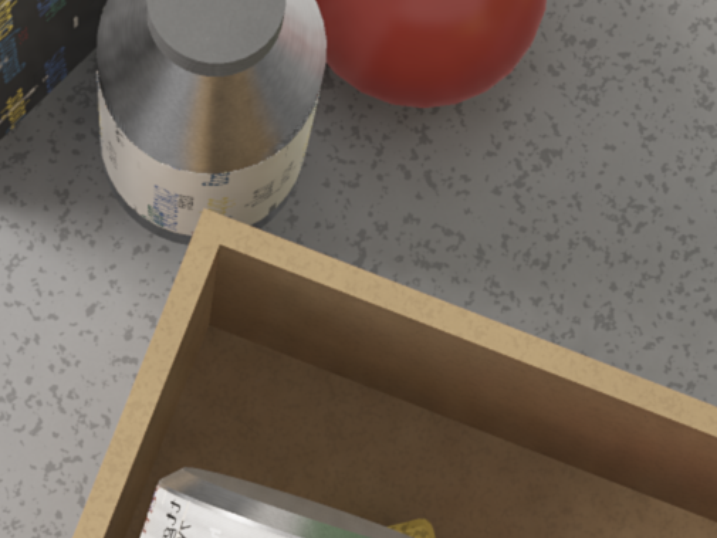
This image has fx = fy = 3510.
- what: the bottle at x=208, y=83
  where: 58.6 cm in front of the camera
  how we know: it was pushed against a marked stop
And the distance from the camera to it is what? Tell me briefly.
The depth at the bottle at x=208, y=83 is 58.6 cm.
